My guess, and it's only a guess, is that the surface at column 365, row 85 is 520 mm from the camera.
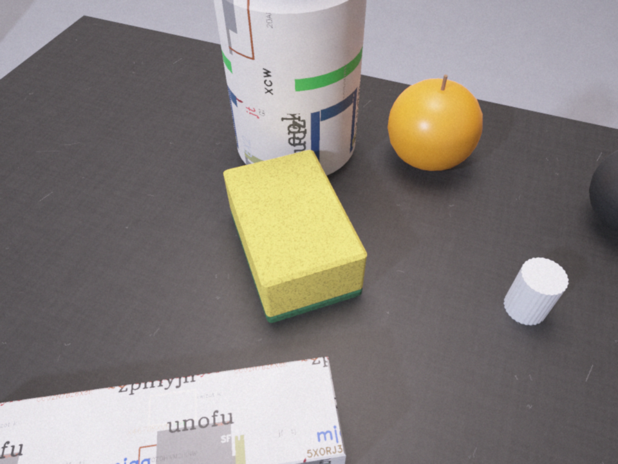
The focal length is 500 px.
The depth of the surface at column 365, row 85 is 419 mm.
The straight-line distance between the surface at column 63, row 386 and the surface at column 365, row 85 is 310 mm.
